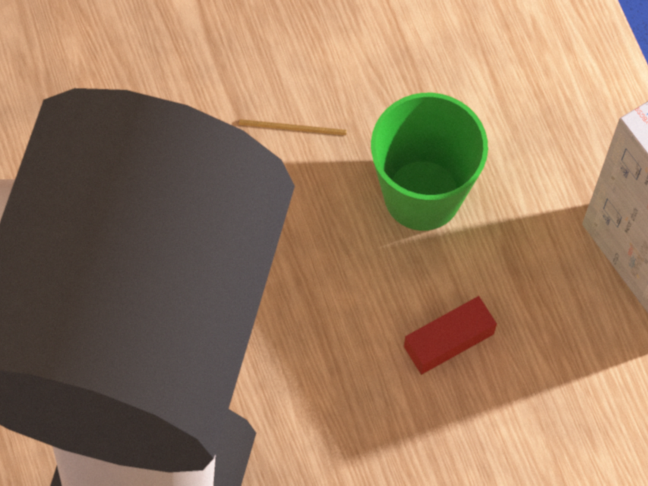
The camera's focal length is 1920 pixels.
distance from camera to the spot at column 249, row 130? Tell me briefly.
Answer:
124.8 centimetres, roughly.
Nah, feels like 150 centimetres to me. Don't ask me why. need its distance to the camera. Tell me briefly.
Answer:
I'd estimate 124.8 centimetres.
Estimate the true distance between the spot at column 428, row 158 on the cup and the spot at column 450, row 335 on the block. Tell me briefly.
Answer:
Roughly 12.5 centimetres in a straight line.
